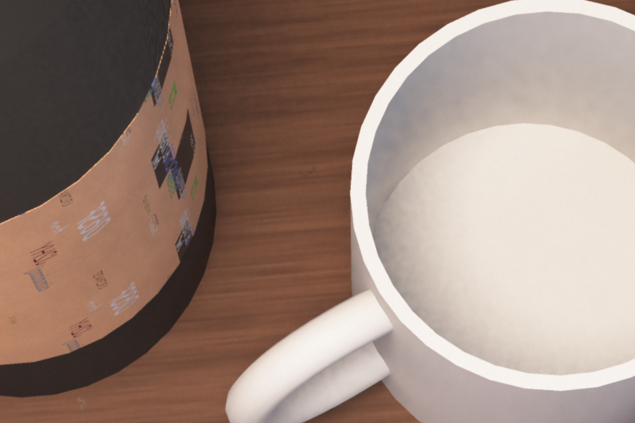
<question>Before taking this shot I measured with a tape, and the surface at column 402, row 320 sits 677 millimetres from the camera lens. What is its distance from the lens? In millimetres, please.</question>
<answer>You said it's 677 millimetres.</answer>
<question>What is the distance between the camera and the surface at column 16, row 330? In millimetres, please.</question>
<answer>Depth: 695 millimetres.</answer>
